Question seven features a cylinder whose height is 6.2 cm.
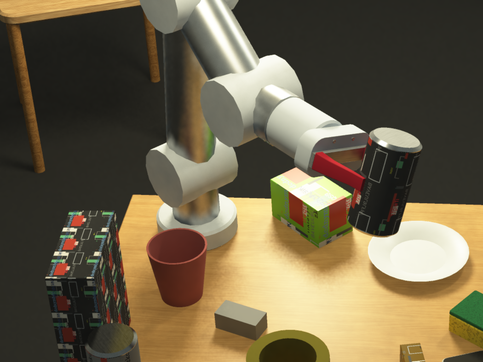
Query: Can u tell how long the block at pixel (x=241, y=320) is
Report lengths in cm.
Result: approx. 8 cm
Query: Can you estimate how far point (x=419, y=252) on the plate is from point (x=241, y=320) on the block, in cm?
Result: approx. 32 cm
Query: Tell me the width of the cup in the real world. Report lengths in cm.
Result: approx. 7 cm
